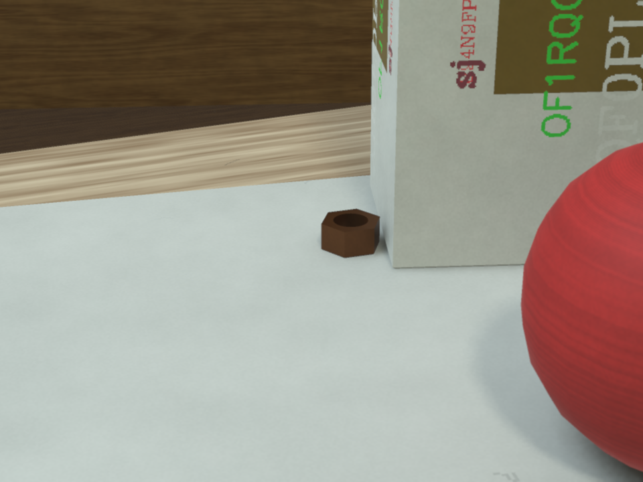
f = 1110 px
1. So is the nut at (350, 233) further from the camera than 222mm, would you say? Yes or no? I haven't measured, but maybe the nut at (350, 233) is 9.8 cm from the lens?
yes
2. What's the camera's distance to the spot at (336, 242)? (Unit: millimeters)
327mm
